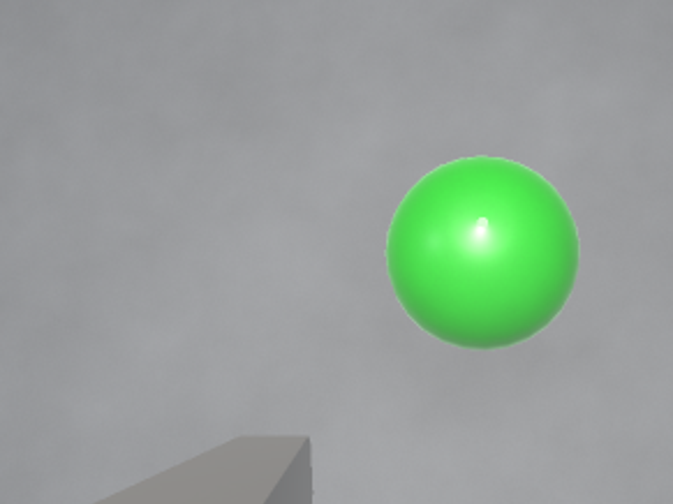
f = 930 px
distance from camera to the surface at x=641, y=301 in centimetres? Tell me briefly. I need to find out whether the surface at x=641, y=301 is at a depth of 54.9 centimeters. The depth of the surface at x=641, y=301 is 33.5 centimeters.
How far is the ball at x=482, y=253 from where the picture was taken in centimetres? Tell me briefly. The distance from the camera to the ball at x=482, y=253 is 28.2 centimeters.
